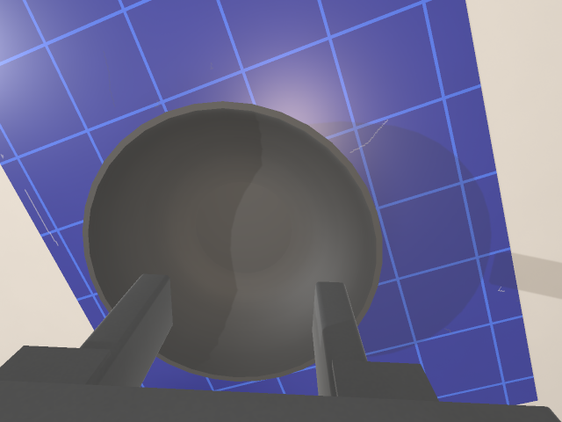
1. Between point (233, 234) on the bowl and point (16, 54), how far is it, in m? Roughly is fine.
0.16 metres
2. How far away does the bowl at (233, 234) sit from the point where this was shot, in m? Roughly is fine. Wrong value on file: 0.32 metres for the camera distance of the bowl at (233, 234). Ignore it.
0.22 metres
